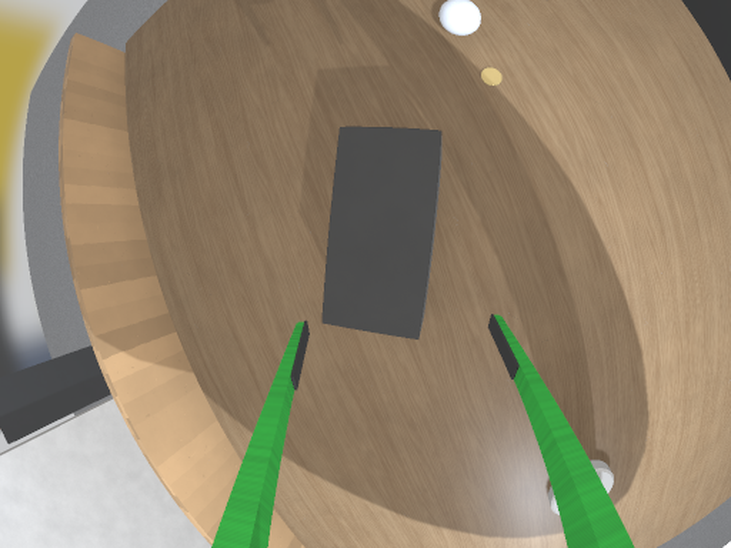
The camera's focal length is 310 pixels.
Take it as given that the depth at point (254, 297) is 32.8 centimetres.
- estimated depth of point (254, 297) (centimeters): 32.8
